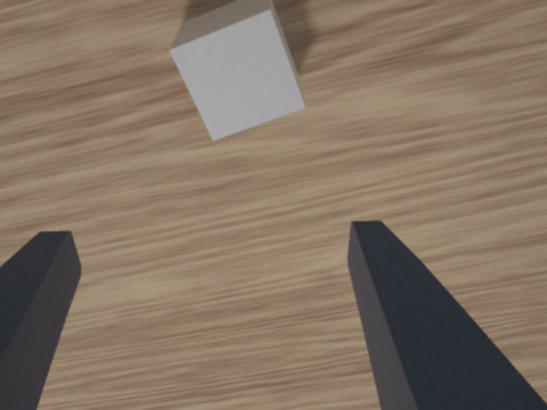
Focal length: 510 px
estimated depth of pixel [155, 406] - 18.1 inches
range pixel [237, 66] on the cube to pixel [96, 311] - 9.6 inches
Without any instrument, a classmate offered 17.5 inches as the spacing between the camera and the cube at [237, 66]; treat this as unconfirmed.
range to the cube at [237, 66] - 9.4 inches
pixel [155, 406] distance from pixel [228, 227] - 8.4 inches
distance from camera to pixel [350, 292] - 15.3 inches
